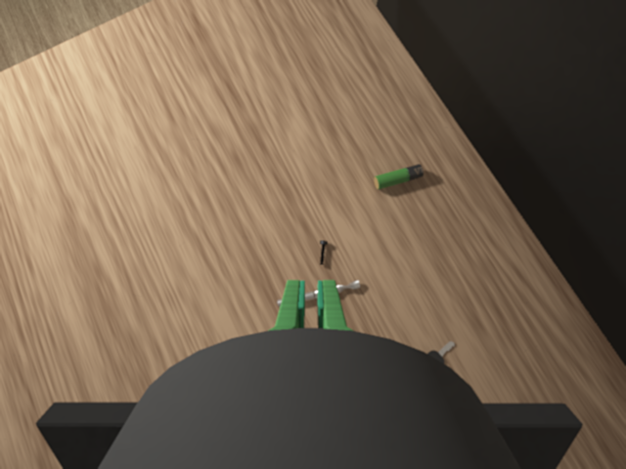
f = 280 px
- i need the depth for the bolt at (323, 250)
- 41.1 centimeters.
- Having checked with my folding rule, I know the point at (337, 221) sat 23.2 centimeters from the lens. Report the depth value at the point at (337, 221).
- 23.2 centimeters.
